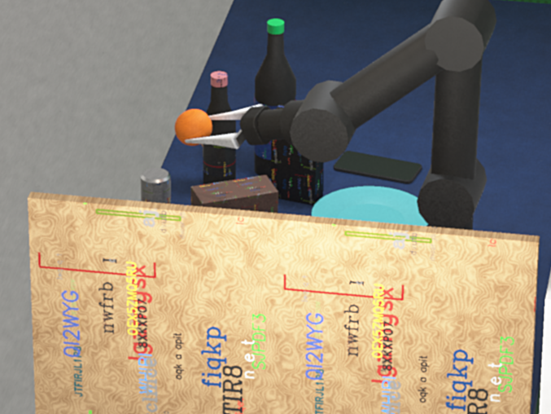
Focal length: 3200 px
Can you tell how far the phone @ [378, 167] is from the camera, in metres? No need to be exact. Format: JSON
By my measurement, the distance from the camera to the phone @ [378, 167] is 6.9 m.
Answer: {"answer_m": 6.9}
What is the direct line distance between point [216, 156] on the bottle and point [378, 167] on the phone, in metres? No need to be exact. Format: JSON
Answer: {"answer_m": 0.4}
